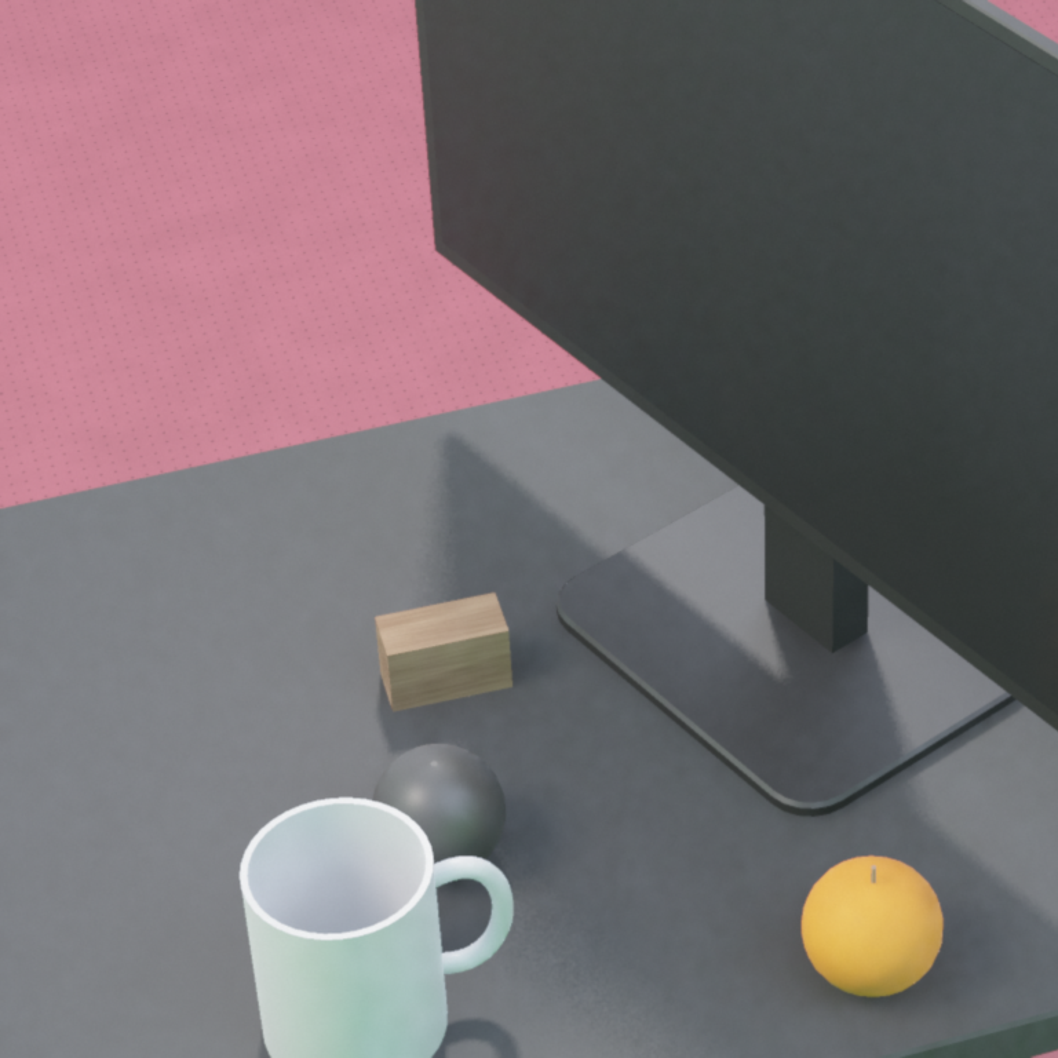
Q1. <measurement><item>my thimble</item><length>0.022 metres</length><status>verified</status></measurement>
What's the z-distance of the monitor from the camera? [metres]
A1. 1.7 metres.

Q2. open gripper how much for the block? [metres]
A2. 0.07 metres.

